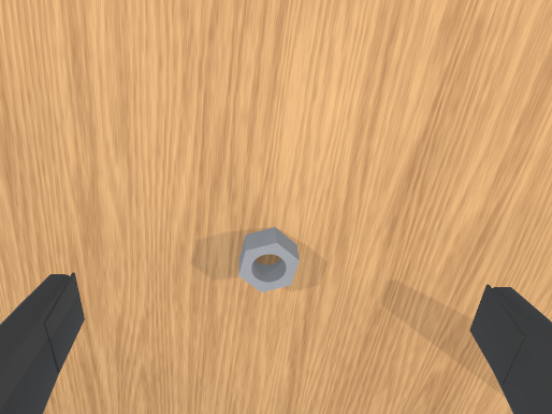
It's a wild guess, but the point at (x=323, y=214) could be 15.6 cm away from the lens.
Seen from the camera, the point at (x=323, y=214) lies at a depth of 20.9 cm.
